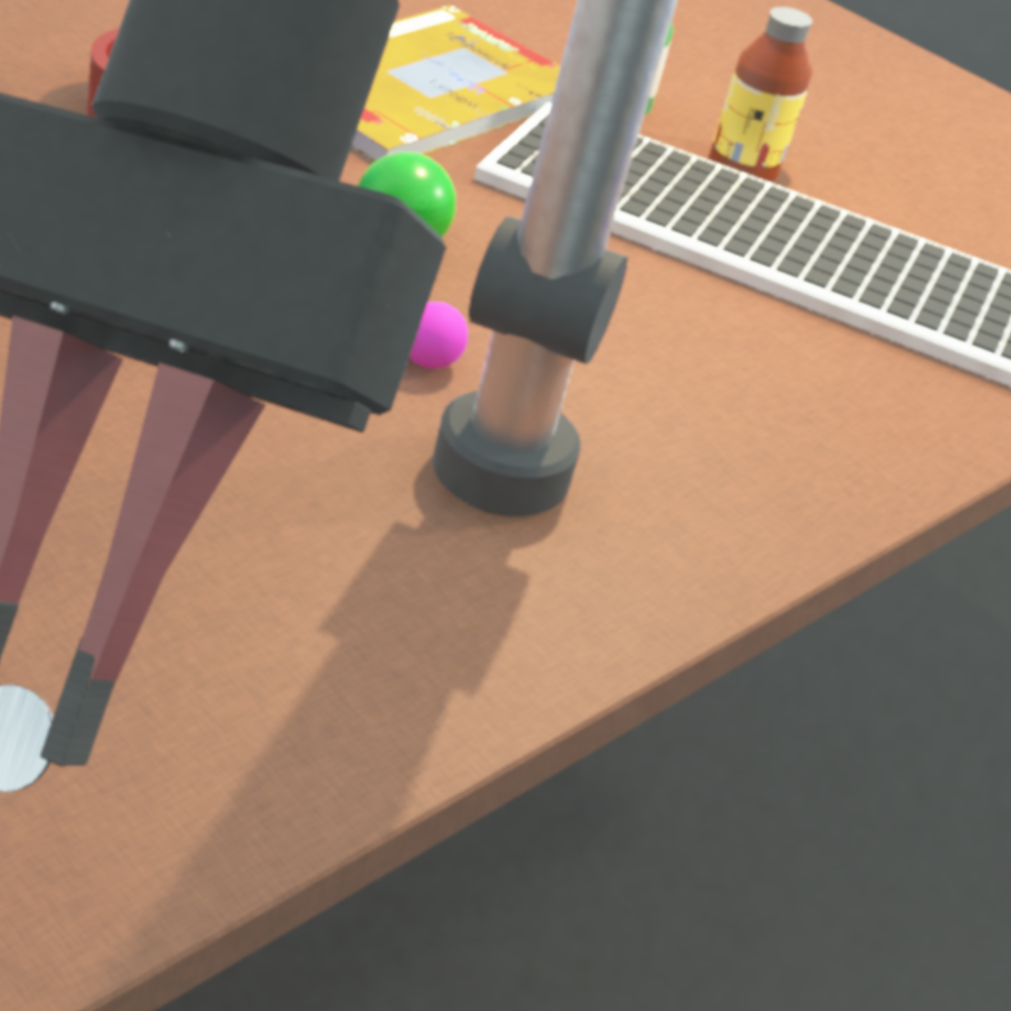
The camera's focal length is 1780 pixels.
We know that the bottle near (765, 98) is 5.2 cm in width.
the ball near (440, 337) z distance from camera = 105 cm.
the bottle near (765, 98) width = 5.2 cm.
